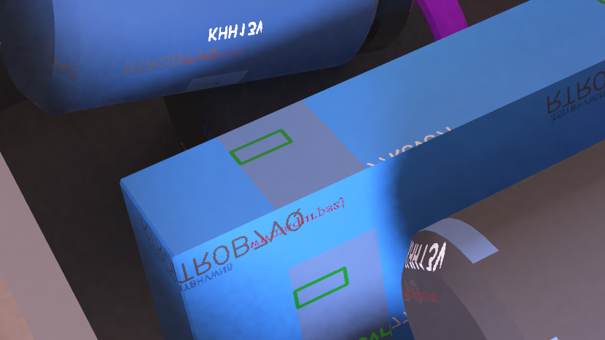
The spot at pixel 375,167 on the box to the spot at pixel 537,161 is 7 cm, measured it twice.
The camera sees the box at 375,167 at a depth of 50.8 cm.
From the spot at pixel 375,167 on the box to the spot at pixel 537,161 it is 7 cm.
